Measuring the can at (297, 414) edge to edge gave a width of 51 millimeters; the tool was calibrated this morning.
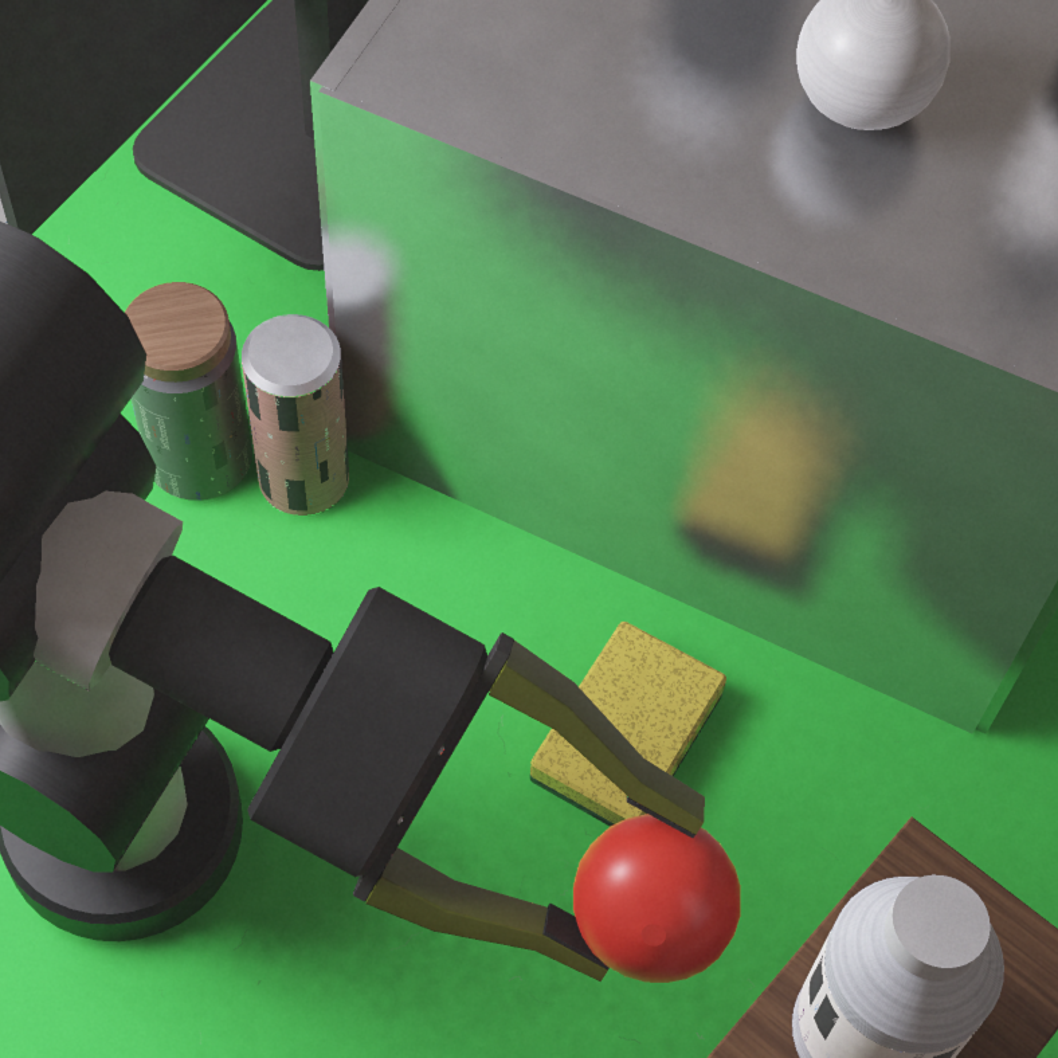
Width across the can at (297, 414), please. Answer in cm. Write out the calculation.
Actual size = 5.1 cm (given)
So the width is 5.1 cm.
